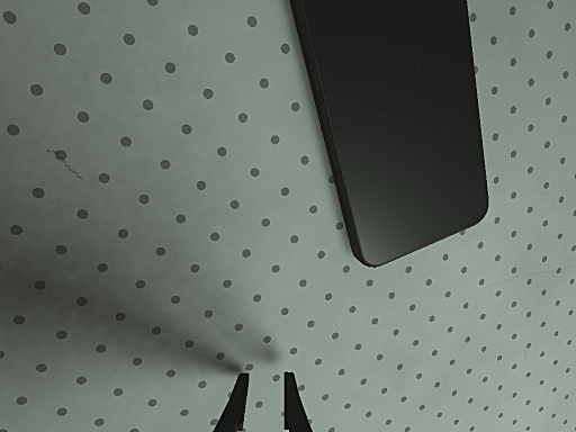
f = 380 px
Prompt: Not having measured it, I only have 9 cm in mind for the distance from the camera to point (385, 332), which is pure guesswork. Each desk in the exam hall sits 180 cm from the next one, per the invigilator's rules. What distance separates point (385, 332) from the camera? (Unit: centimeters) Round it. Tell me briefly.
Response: Somewhere near 18 cm.

